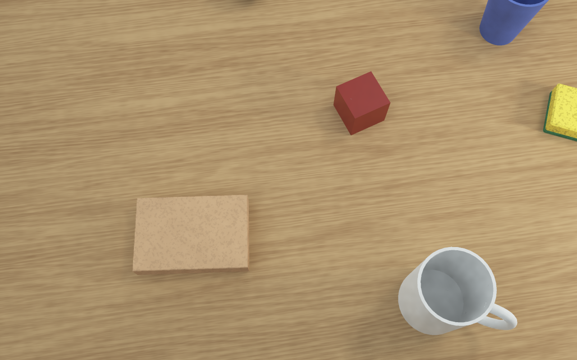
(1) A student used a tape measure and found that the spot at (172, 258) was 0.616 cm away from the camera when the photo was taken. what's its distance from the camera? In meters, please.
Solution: About 0.616 m, going by the photo. Is 0.616 cm a typo?
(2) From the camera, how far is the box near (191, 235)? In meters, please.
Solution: 0.625 m
